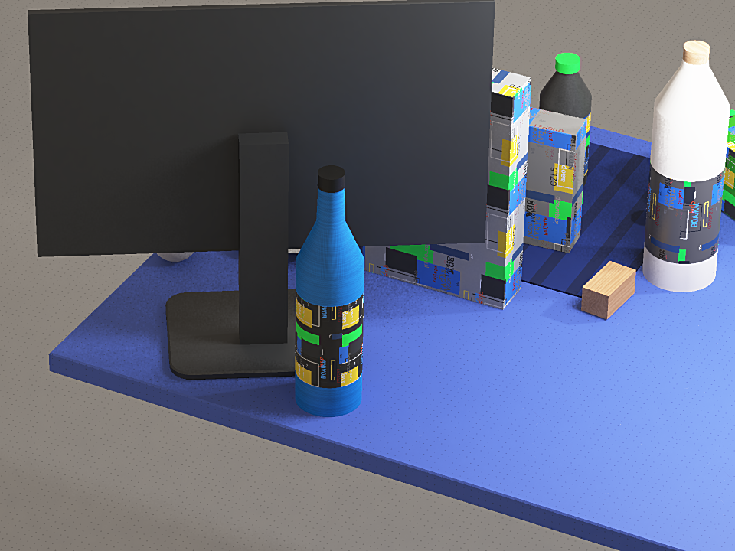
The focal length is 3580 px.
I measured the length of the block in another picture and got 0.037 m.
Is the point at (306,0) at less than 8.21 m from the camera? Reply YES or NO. YES.
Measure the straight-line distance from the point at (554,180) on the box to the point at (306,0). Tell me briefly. Roughly 2.47 m.
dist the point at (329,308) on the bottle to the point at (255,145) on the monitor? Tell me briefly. 0.2 m or so.
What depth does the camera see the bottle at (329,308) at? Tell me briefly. Approximately 3.95 m.
